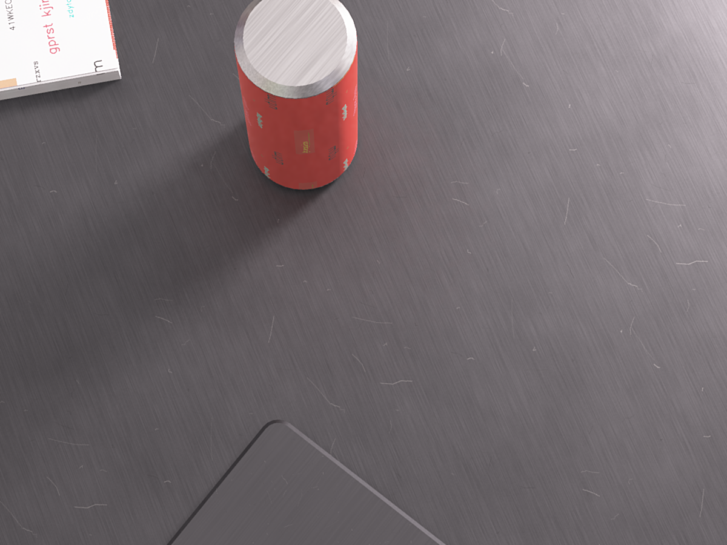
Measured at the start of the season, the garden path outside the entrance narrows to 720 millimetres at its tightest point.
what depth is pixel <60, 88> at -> ~1031 millimetres
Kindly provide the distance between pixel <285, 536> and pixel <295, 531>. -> ~5 millimetres
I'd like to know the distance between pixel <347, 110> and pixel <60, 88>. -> ~170 millimetres
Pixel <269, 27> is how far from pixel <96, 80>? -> ~162 millimetres
